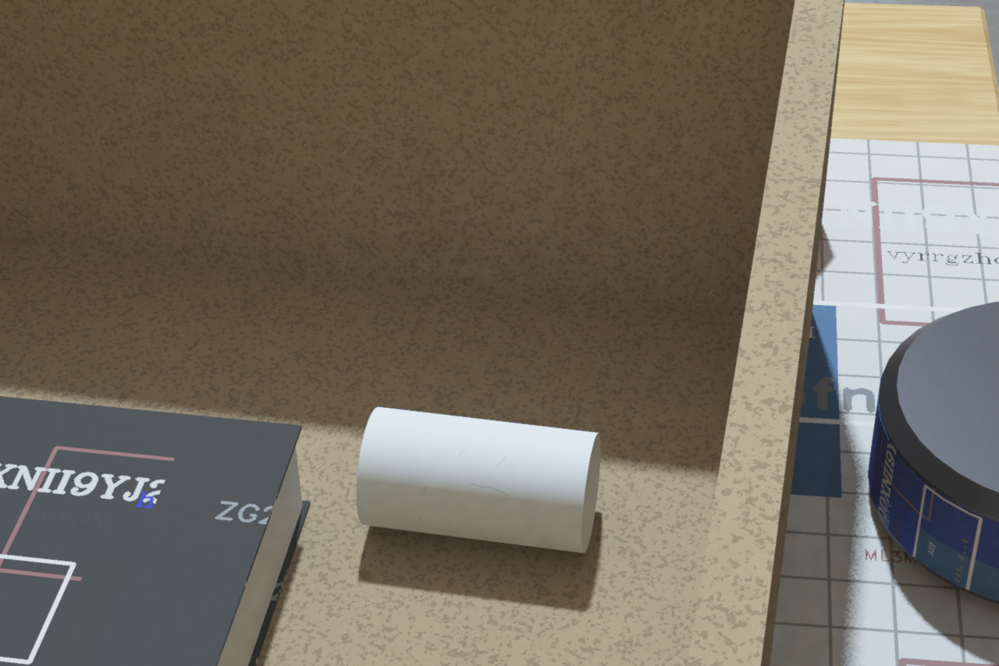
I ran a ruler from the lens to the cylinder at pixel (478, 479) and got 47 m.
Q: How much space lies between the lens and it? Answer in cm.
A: It looks closer to 47.2 centimeters, so I'd double-check that 47 m.
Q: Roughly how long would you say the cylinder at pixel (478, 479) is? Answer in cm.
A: 5.9 centimeters
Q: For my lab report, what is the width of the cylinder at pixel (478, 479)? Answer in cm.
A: 2.9 centimeters
